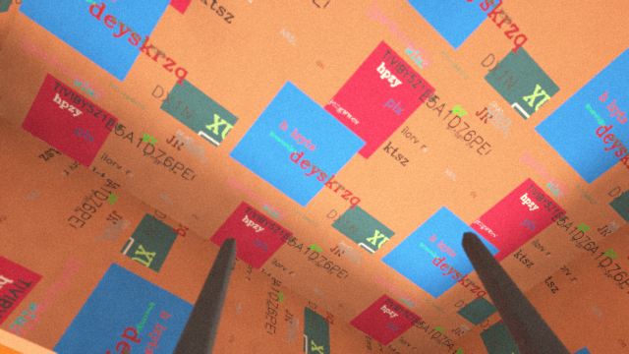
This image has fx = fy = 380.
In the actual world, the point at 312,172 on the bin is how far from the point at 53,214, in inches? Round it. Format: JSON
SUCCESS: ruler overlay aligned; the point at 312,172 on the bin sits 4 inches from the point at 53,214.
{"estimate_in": 4}
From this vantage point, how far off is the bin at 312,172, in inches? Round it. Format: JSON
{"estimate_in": 7}
